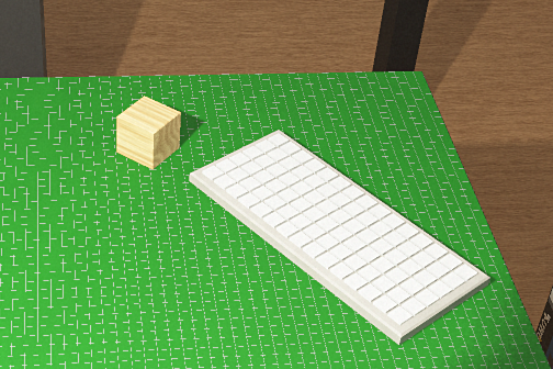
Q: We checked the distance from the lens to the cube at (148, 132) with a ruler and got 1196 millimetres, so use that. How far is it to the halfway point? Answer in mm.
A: 598
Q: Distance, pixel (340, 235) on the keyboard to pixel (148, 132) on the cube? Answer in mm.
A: 231
